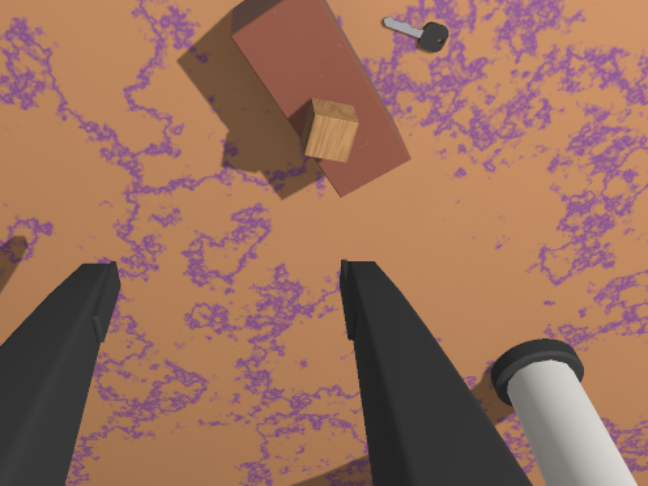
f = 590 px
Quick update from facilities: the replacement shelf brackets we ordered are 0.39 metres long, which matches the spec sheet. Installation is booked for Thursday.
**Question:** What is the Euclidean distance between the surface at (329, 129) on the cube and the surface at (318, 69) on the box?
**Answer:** 0.039 metres

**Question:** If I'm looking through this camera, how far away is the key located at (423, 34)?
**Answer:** 0.42 metres

